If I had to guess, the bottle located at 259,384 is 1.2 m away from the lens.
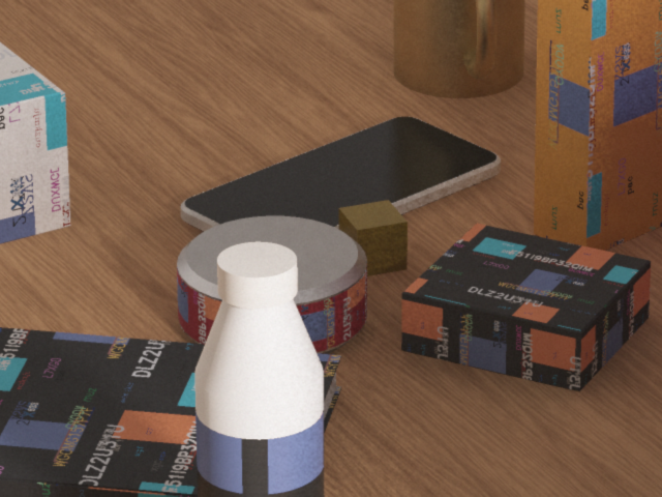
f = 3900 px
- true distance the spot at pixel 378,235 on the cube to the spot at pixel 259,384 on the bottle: 0.34 m.
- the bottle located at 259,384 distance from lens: 1.47 m.
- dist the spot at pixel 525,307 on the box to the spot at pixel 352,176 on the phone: 0.2 m.
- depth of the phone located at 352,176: 1.88 m.
